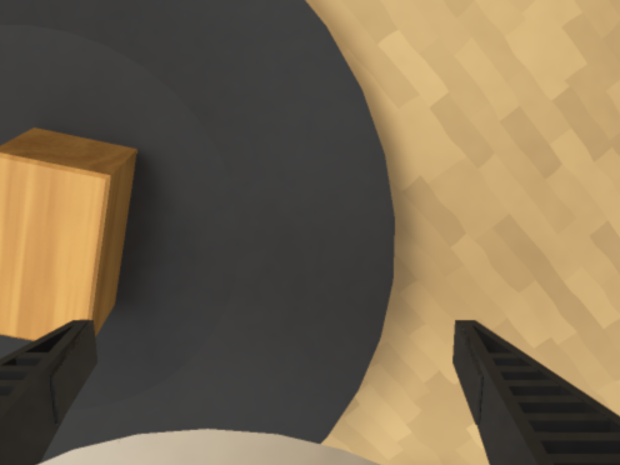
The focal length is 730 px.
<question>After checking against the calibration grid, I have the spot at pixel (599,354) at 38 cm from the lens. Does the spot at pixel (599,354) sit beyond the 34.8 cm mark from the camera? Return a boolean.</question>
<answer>true</answer>
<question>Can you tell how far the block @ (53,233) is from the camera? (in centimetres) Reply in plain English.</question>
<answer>The block @ (53,233) is at a depth of 29.7 cm.</answer>
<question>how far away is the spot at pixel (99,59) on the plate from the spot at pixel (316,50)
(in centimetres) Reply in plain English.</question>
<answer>Measured in 3D, the distance from the spot at pixel (99,59) on the plate to the spot at pixel (316,50) is 9.9 cm.</answer>
